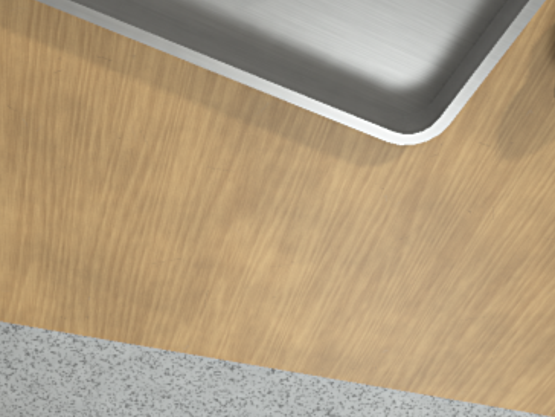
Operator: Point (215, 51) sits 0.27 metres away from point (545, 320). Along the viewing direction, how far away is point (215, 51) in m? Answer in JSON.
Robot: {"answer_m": 0.336}
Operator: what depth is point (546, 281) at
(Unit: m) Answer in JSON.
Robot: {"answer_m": 0.45}
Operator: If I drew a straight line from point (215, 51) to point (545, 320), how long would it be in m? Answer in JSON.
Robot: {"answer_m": 0.27}
